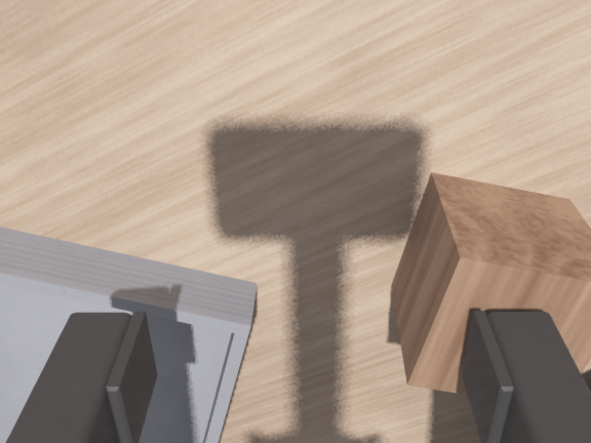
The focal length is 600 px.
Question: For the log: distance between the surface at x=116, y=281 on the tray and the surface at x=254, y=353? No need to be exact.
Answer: 5 cm

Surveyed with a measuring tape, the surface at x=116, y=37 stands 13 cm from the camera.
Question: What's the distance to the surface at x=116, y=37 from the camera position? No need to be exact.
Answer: 13 cm

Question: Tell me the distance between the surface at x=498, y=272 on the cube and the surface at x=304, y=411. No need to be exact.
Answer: 10 cm

